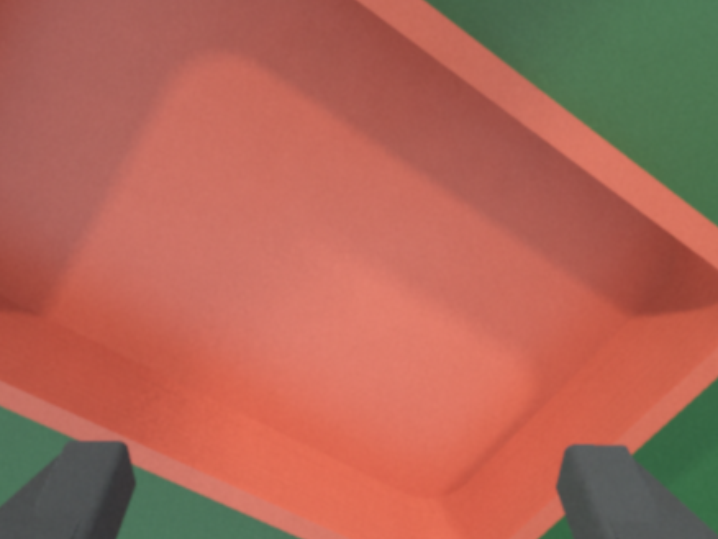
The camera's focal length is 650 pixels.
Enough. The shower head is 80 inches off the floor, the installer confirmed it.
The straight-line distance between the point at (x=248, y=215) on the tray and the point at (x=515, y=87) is 3 inches.
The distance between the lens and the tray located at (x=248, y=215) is 7 inches.
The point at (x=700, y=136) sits 7 inches from the camera.
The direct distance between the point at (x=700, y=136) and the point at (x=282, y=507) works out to 6 inches.
